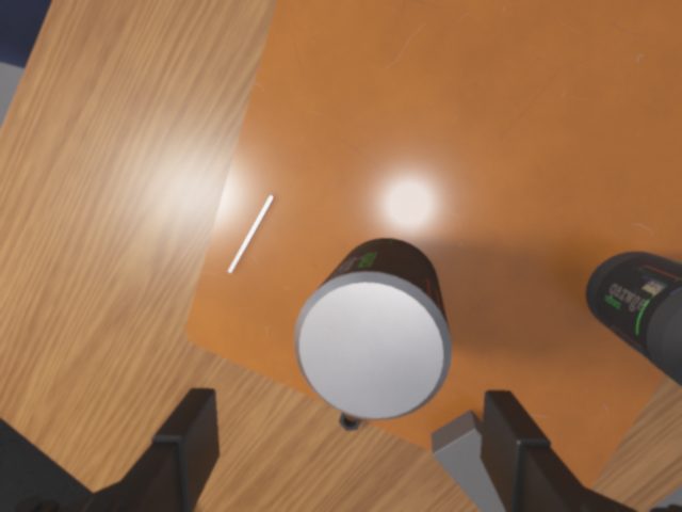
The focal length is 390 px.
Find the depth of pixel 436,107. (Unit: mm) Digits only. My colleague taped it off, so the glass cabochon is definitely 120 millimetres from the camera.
254
